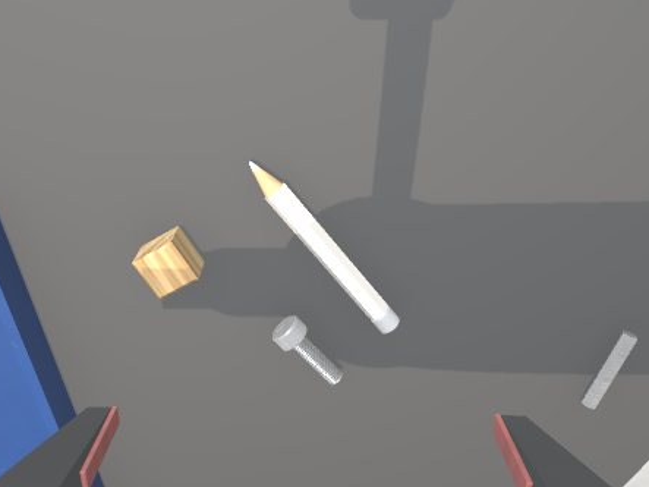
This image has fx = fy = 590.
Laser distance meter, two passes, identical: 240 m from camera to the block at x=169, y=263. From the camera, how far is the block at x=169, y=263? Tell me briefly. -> That 240 m doesn't fit this picture. I'd estimate 240mm.
